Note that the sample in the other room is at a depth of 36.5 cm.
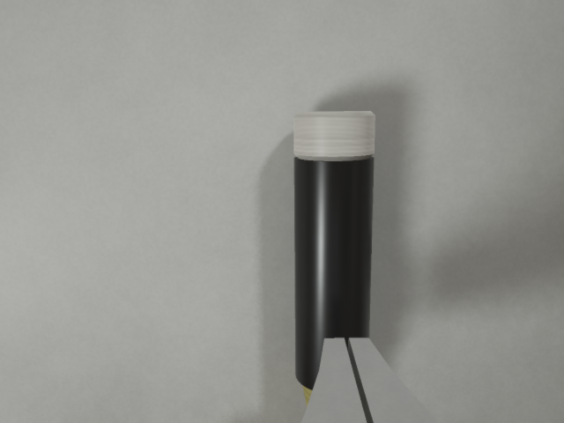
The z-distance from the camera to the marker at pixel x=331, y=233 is 10.1 cm.
